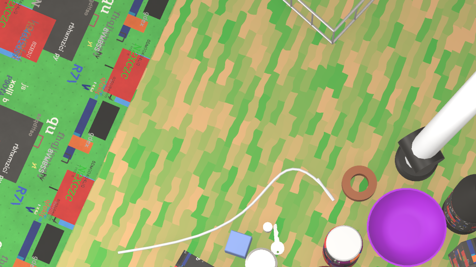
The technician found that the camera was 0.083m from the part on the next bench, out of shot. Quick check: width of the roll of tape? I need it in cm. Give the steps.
Depth: about 250.6 cm
Opposite edges: (342, 183), (376, 183)
Apparent size = 376 - 342 = 34 px
Focal length: about 1450 px
Physical size = depth * apparent size / focal length = 250.6 * 34 / 1450 = 5.9 cm
